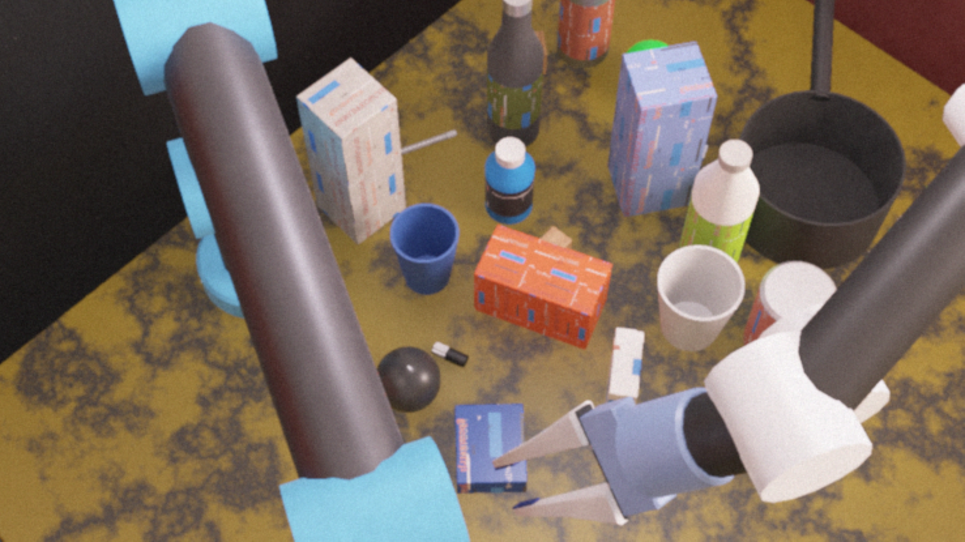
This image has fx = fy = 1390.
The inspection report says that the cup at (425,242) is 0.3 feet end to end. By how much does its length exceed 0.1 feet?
0.2 feet
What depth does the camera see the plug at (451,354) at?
~4.4 feet
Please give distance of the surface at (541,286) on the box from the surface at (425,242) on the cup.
~0.5 feet
